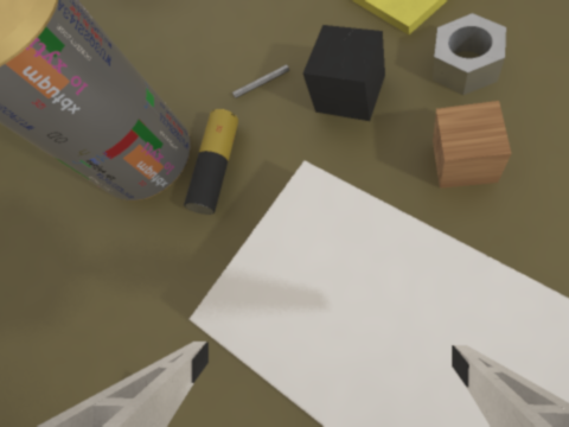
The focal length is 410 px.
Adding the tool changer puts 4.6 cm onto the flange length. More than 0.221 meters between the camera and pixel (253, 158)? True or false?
true
